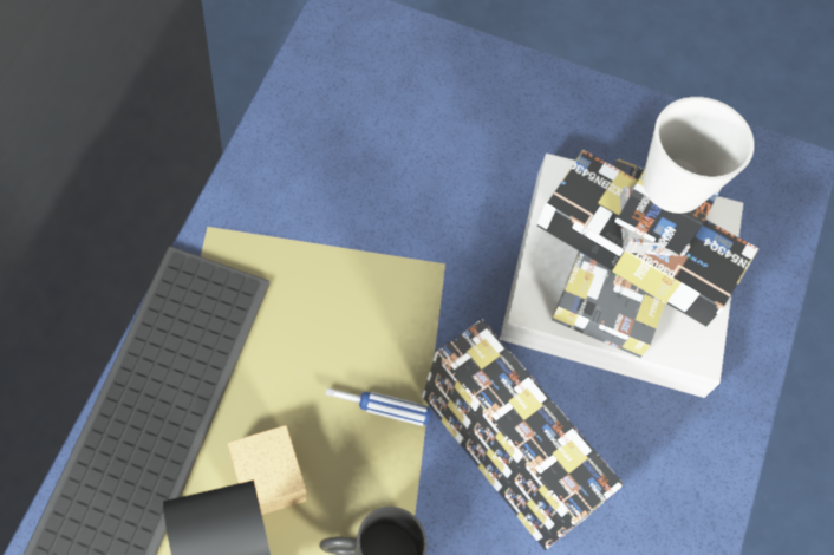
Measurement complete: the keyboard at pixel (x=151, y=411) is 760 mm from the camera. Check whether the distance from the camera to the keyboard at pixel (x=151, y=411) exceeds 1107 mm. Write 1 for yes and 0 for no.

0

